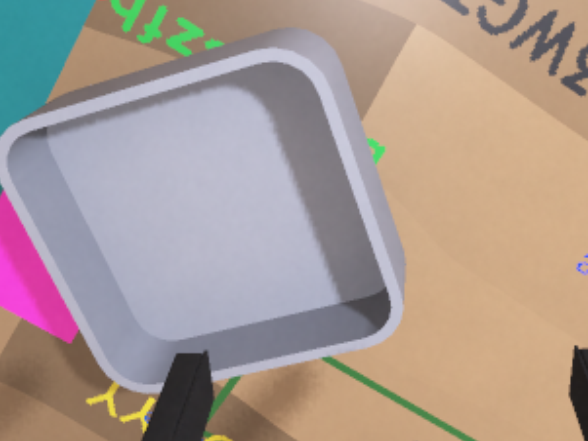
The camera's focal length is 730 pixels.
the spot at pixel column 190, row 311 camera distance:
27.8 cm
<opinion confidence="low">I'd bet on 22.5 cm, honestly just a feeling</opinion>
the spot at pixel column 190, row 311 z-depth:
27.8 cm
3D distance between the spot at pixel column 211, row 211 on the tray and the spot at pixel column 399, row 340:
8.4 cm
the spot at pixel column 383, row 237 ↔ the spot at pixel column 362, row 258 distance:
3.2 cm
